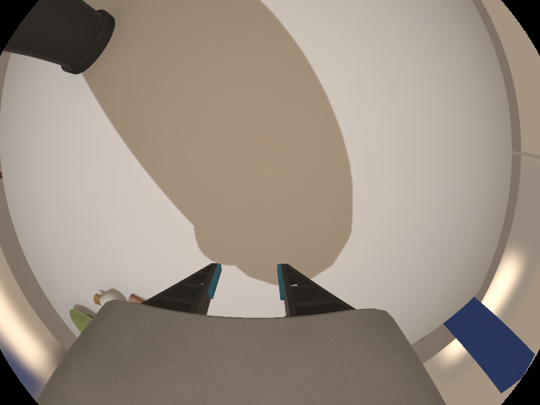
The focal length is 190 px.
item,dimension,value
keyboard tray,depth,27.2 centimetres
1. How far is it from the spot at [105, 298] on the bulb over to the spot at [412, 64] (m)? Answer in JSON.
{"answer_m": 0.494}
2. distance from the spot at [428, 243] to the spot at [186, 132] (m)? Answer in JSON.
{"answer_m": 0.339}
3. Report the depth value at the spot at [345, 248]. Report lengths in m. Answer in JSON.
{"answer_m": 0.197}
